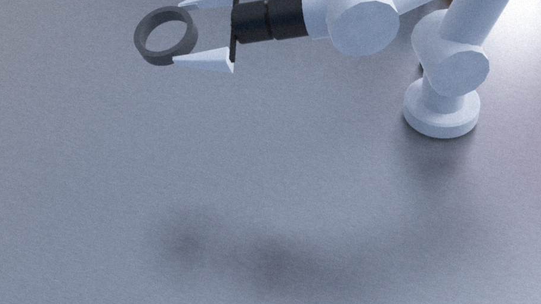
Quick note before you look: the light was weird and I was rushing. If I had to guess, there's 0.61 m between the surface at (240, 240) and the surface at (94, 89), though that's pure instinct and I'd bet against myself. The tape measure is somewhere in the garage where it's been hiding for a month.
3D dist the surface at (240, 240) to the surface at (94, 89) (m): 0.44
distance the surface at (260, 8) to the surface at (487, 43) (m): 0.61
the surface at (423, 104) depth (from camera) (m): 1.76
